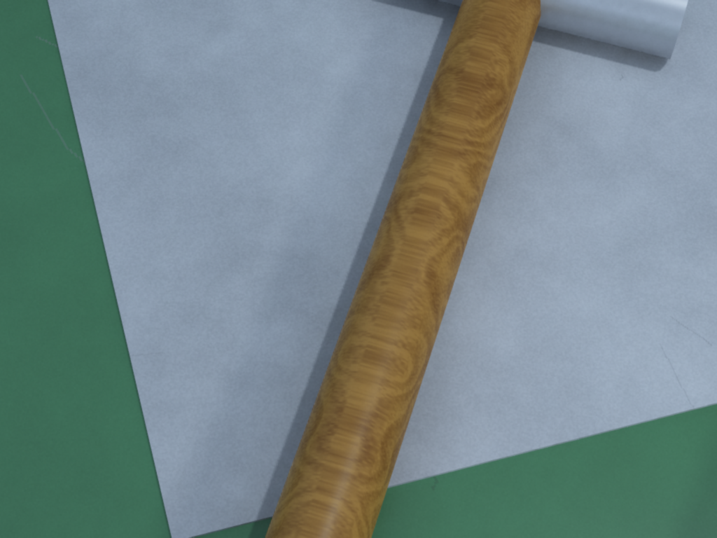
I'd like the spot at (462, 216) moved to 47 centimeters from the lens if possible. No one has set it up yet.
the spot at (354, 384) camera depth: 36 centimeters
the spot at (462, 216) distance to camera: 40 centimeters
